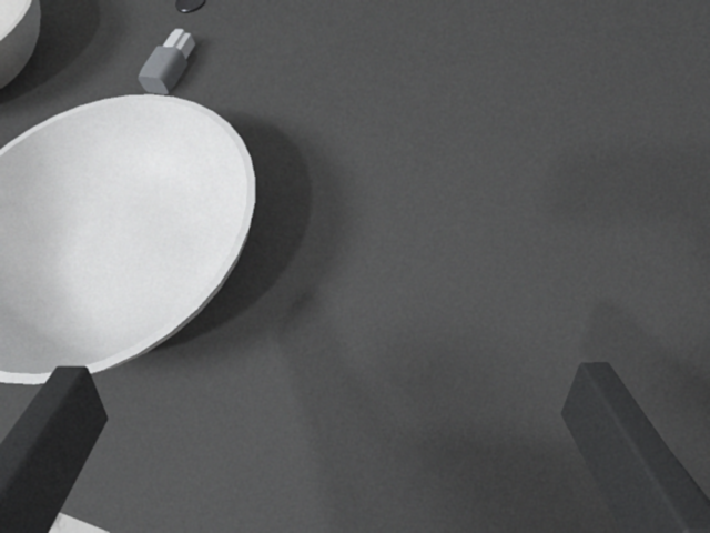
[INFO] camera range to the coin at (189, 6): 28.4 centimeters.
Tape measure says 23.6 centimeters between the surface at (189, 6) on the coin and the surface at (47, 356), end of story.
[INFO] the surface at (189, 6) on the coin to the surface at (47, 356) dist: 23.6 centimeters.
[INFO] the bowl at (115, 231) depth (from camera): 21.1 centimeters.
